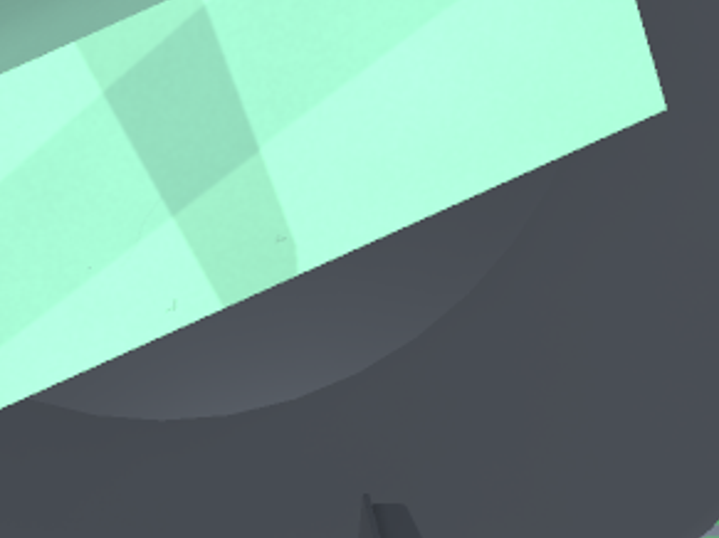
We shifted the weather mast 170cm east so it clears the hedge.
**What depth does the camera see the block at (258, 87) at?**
13.5cm

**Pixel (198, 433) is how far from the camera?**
19.8cm

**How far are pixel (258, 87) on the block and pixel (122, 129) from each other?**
1.5cm

